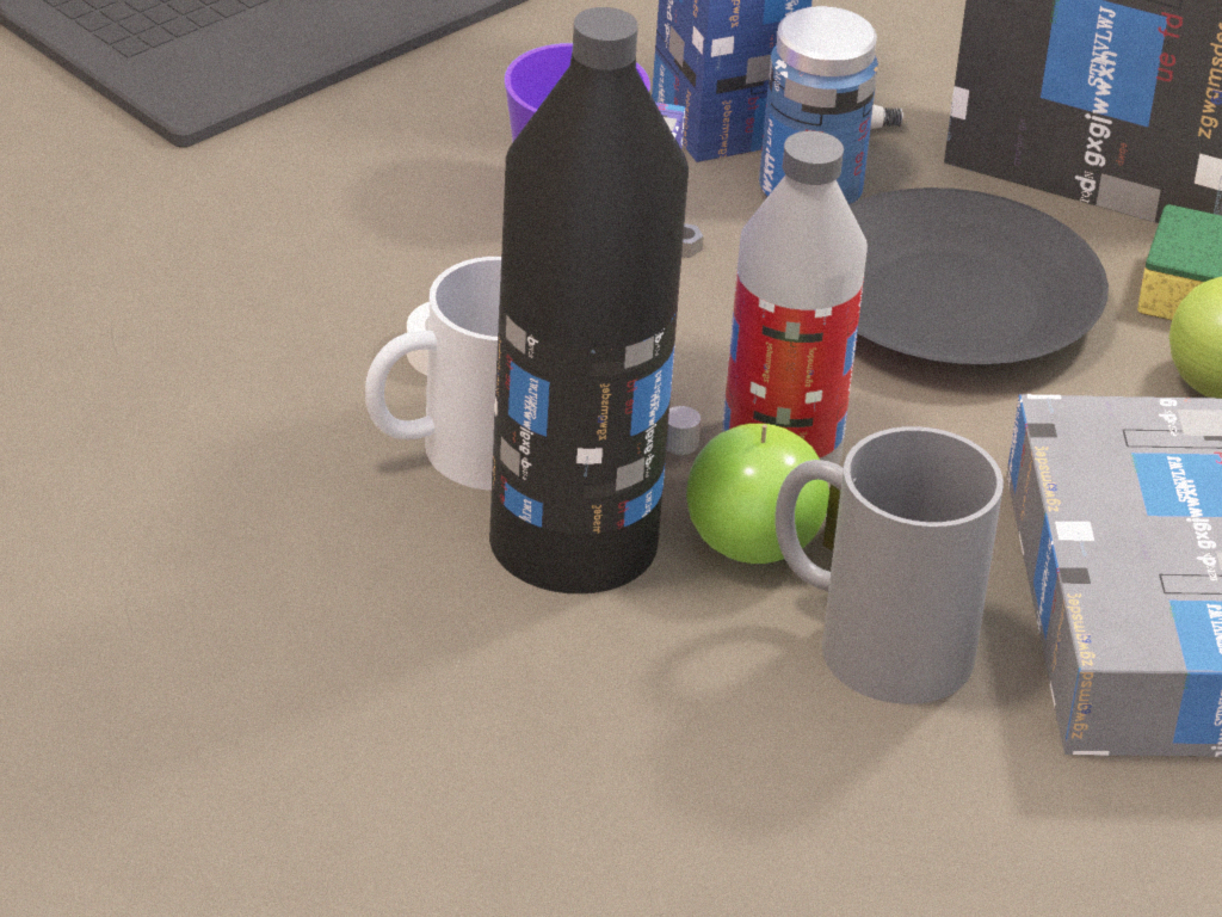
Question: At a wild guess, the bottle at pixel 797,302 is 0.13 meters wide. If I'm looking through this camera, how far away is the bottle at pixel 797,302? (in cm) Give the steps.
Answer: True size ~ 6.5 cm
Opposite edges: (735, 287), (860, 301)
Size in pixels = sqrt((860 - 735)**2 + (301 - 287)**2) = 126 px
Focal length ~ 3480 px
Distance = focal length * true size / size in pixels = 3480 * 6.5 / 126 = 179.5 cm
